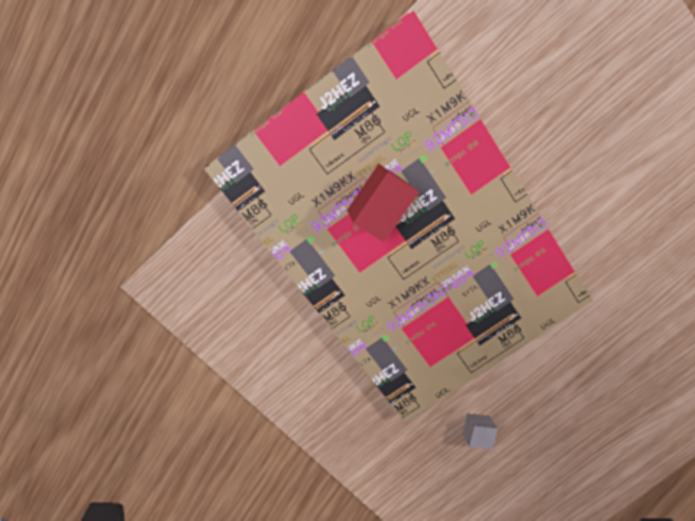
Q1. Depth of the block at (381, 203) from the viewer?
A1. 36.2 cm

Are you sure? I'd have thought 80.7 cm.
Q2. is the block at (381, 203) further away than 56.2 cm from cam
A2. No

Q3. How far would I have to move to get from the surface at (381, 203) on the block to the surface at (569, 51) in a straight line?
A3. 16.6 cm

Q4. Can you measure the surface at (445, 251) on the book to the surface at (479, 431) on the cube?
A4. 14.7 cm

